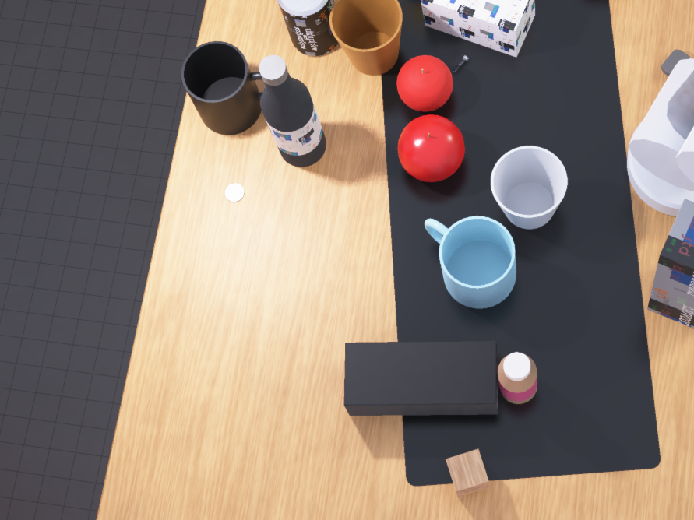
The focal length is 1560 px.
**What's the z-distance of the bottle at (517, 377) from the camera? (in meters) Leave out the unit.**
1.73

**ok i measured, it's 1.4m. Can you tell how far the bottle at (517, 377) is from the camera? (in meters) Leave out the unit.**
1.4

